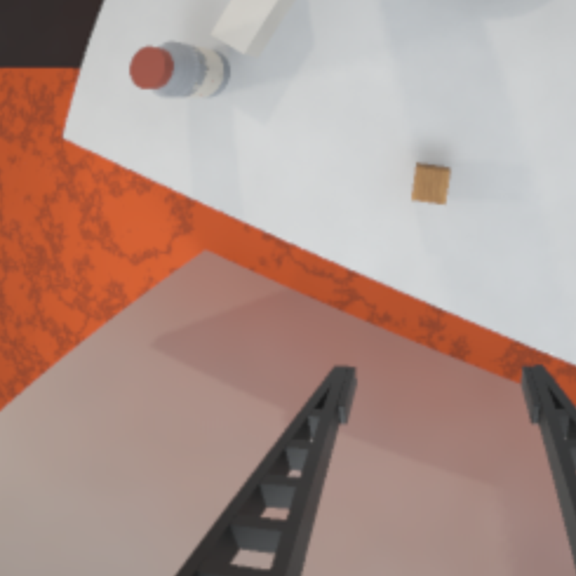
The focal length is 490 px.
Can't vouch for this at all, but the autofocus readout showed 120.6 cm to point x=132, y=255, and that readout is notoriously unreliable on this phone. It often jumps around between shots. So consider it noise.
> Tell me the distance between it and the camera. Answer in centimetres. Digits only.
123.1
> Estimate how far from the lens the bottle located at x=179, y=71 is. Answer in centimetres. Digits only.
32.8
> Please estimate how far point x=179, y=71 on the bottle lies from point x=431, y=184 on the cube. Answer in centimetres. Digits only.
20.9
